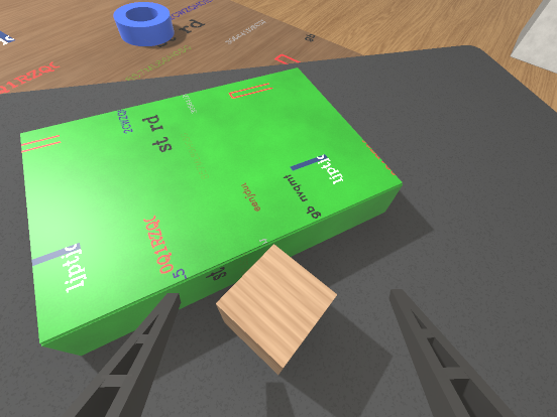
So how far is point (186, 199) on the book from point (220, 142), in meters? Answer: 0.048
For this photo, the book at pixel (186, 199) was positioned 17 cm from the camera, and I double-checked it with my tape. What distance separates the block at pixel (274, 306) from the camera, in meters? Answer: 0.134
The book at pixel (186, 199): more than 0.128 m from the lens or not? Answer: Yes.
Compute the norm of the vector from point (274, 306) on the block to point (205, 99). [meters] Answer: 0.162
